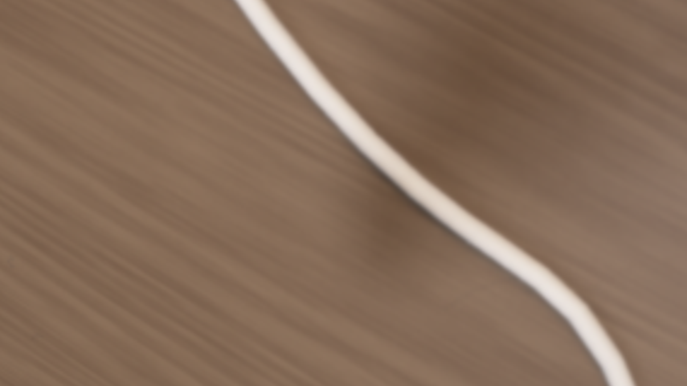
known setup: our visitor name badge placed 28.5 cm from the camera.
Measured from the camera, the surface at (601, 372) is 16 cm away.
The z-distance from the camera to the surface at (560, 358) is 16.2 cm.
